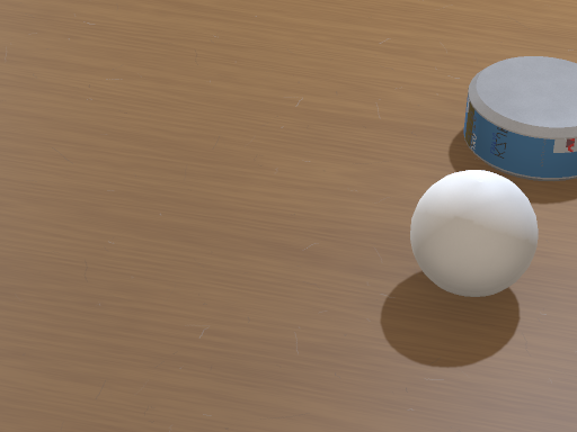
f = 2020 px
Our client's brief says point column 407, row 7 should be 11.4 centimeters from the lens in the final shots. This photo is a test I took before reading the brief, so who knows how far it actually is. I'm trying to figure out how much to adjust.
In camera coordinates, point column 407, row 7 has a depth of 127 centimeters.
